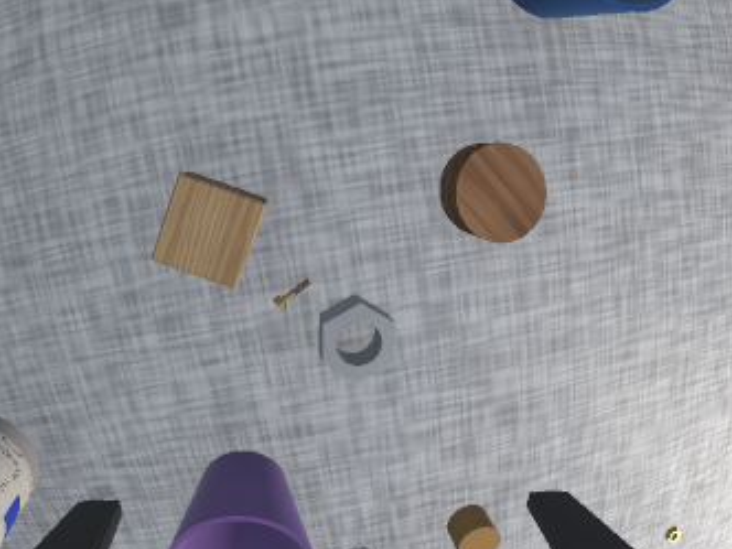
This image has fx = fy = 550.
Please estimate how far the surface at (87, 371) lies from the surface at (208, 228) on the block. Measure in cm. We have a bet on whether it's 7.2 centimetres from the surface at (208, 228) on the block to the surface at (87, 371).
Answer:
roughly 12.5 cm
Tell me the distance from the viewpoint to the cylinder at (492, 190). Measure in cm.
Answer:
roughly 27.7 cm
